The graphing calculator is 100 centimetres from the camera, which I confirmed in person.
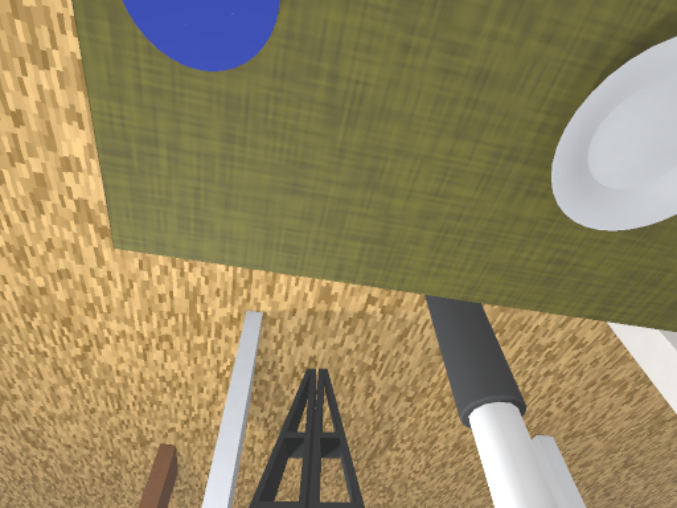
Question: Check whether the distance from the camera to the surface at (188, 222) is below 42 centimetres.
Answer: Yes

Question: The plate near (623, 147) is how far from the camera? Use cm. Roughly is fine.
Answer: 31

